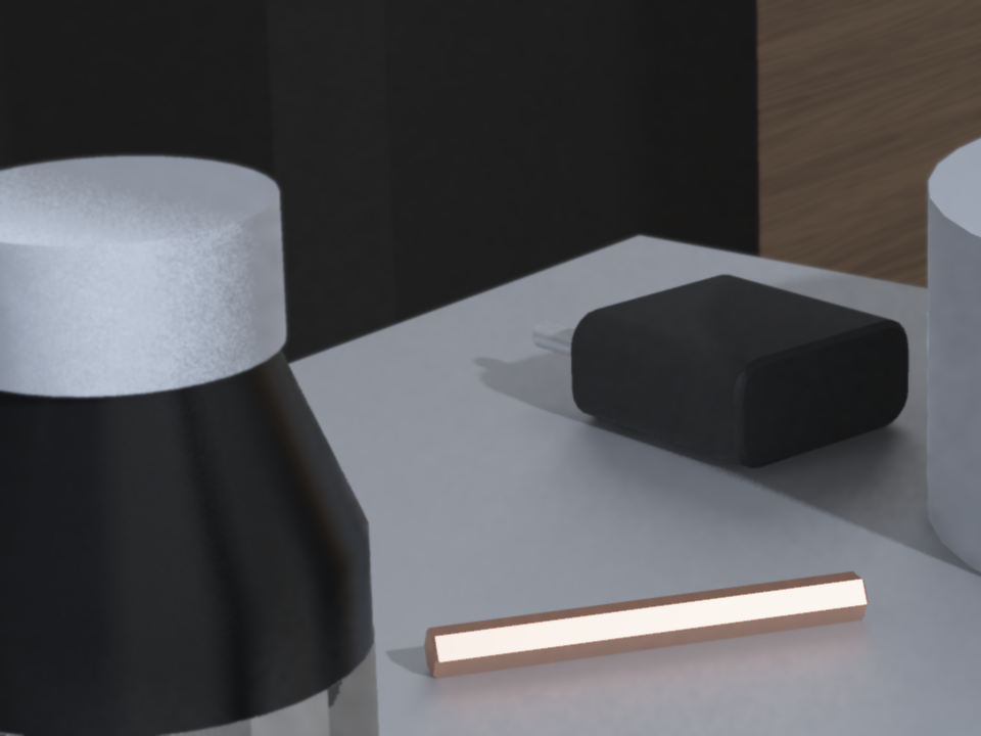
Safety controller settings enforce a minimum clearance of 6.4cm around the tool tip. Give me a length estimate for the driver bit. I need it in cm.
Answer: 6cm
